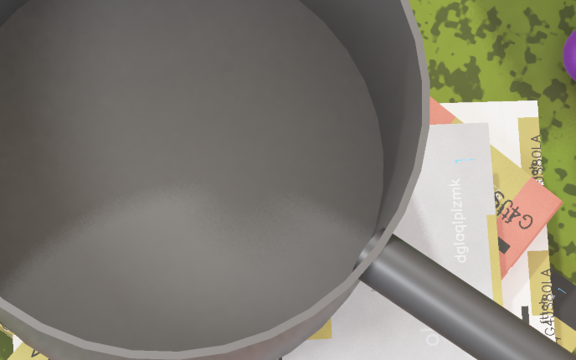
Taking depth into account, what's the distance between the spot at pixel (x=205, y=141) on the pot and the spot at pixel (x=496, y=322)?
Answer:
0.186 metres.
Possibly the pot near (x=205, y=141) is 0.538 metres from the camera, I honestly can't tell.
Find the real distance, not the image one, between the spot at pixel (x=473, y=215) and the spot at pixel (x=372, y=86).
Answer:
0.071 metres.
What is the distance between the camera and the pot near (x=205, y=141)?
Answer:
0.846 metres.
